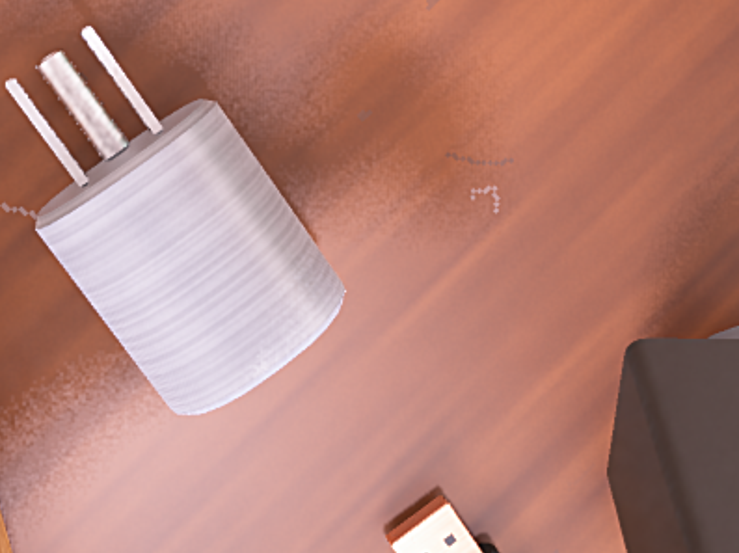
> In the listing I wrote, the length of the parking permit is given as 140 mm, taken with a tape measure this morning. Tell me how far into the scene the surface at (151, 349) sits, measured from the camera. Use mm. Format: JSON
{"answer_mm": 175}
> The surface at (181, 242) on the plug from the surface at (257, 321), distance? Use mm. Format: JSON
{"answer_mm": 15}
